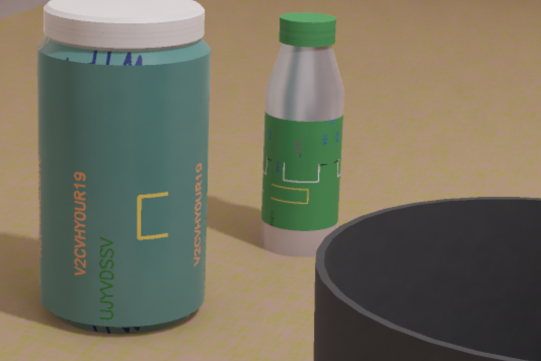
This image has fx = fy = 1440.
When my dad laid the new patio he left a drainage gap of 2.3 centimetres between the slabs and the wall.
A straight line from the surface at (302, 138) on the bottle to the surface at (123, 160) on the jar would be 14.8 centimetres long.
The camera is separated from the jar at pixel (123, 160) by 64 centimetres.
